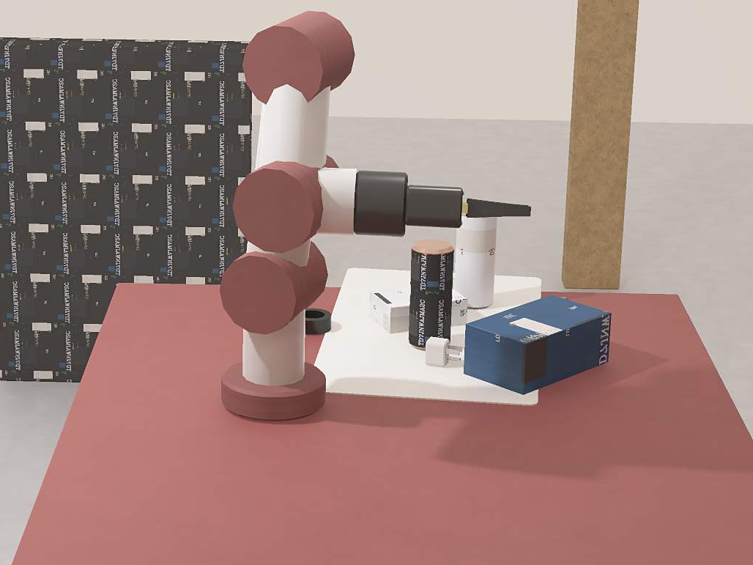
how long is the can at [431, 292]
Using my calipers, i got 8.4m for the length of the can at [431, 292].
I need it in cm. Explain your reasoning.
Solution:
8.4m can't be right, so I'll go by the picture.
Depth ~ 234.9 cm
Edge pixels: (429, 337), (433, 239)
Apparent span = sqrt((433 - 429)**2 + (337 - 239)**2) = 98 px
Focal length ~ 1880 px
True span = depth * apparent span / focal length = 234.9 * 98 / 1880 = 12.2 cm
